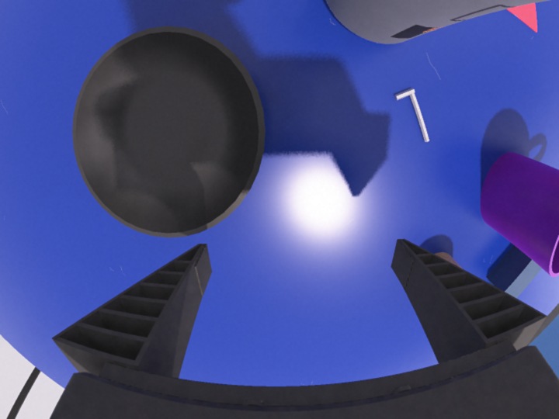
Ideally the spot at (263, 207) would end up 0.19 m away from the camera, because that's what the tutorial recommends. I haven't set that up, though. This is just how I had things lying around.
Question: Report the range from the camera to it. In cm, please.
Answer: 16.1 centimetres

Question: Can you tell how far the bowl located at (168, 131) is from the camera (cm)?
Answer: 13.5 centimetres

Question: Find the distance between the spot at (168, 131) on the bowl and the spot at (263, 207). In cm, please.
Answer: 7.6 centimetres

